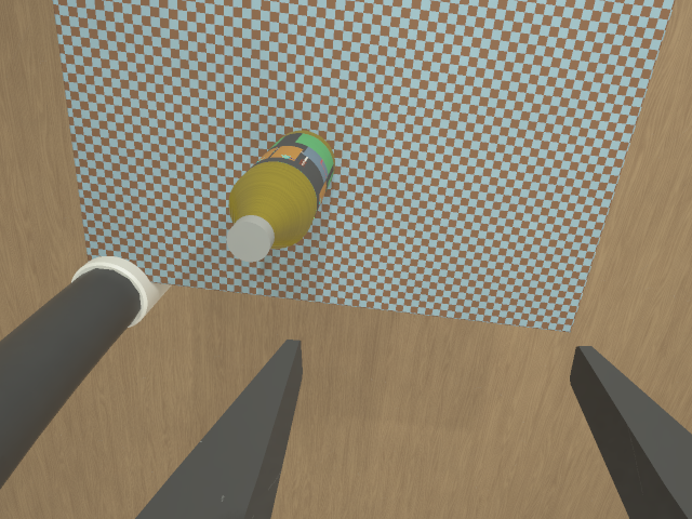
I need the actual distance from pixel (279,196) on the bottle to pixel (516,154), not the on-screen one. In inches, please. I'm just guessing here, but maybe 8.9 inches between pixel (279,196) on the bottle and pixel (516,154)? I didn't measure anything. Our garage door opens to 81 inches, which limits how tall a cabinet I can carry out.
10.8 inches
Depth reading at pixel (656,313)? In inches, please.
54.5 inches
